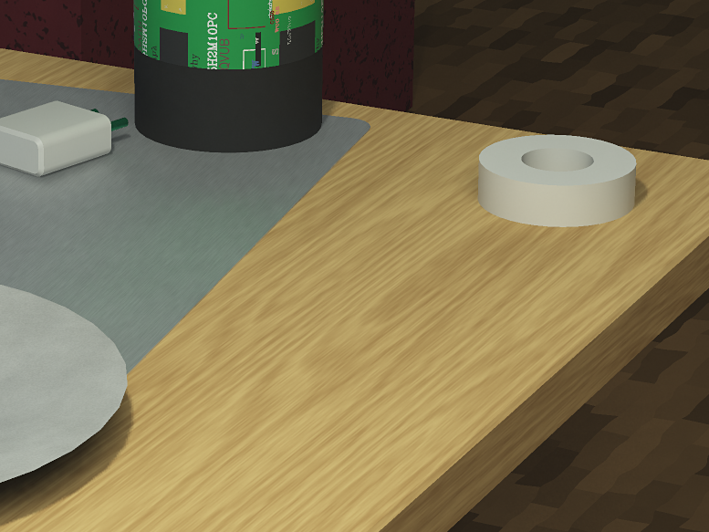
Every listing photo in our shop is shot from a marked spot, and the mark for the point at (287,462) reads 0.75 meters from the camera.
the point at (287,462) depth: 0.75 meters
